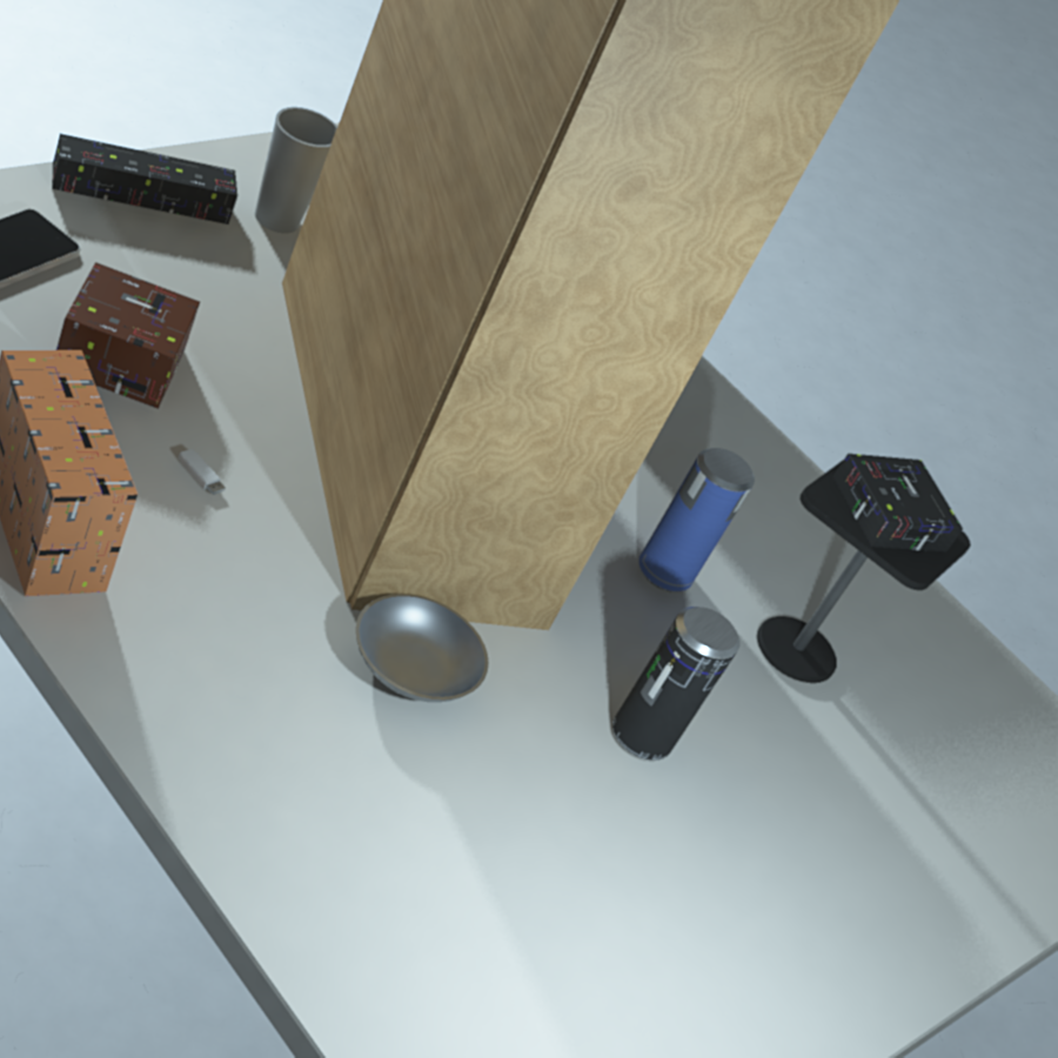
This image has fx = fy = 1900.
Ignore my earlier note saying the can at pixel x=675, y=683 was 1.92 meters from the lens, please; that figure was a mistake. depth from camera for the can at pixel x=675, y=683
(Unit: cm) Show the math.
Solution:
Actual size ≈ 5.2 cm
Edge pixels: (646, 665), (703, 702)
Size in pixels = sqrt((703 - 646)^2 + (702 - 665)^2) = 68 px
Depth = focal length * actual size / size in pixels = 1900 * 5.2 / 68 = 145.3 cm
